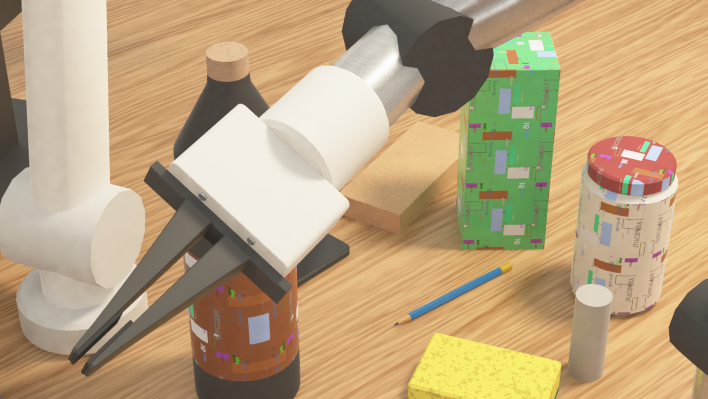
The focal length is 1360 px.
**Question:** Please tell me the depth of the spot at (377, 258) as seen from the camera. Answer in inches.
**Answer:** It's 50.5 inches away.

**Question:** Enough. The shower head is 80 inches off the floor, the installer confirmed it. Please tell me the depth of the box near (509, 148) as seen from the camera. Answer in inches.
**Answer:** I'd estimate 48.4 inches.

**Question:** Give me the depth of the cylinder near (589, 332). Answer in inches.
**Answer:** 43.7 inches from the camera.

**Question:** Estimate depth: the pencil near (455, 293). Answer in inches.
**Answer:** About 48.4 inches from the camera.

